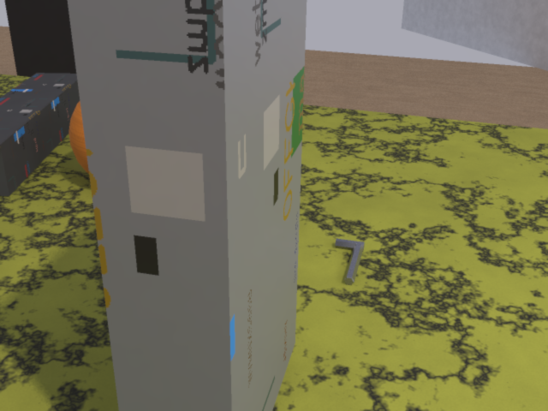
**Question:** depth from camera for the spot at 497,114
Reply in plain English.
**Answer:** It's about 135 in away.

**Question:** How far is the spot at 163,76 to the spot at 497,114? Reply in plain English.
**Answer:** It's about 139.6 in.

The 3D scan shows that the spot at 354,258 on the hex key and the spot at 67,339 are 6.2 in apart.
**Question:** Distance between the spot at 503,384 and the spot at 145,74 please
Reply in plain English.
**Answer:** It comes to 8.2 in.

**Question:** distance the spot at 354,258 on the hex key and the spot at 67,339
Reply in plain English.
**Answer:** From what you told me, 6.2 in.

